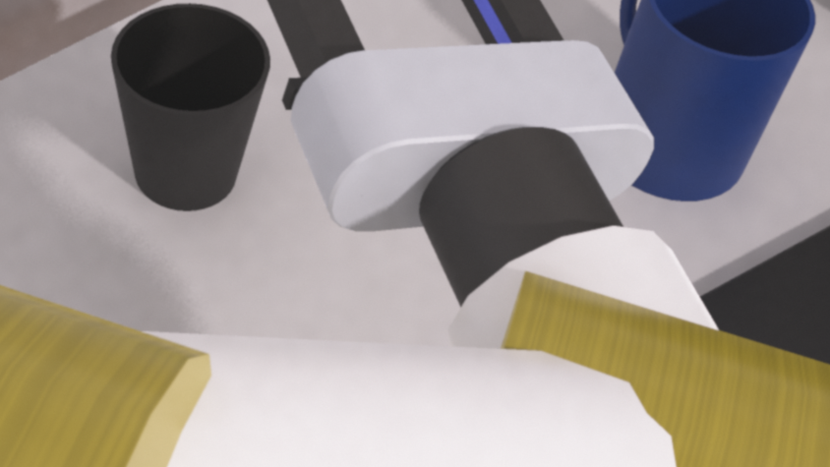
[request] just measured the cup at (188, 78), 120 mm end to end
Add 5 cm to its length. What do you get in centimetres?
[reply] 17
